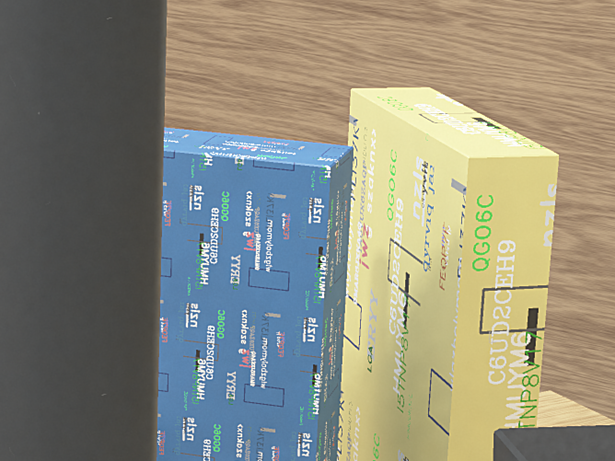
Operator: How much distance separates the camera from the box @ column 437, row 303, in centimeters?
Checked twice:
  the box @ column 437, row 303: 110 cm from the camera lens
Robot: 110 cm
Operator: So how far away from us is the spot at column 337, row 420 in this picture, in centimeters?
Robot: approx. 105.3 cm
